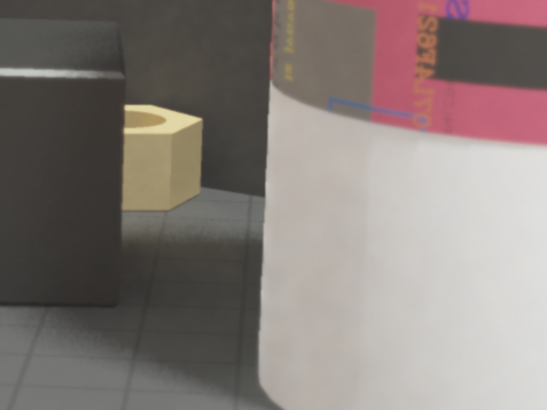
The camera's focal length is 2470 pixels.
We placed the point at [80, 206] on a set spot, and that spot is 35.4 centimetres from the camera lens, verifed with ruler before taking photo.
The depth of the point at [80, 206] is 35.4 centimetres.
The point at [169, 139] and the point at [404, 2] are 13.4 centimetres apart.
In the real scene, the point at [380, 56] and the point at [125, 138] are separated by 13 centimetres, point to point.
